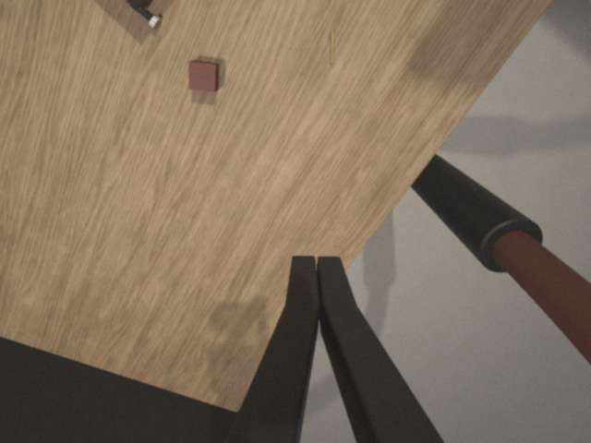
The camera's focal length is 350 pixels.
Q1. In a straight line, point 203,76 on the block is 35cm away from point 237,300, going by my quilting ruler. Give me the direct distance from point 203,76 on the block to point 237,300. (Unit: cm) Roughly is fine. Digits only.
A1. 35

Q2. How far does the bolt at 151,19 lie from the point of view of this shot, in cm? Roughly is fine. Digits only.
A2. 38

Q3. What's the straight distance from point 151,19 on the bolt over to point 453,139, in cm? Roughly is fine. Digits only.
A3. 120

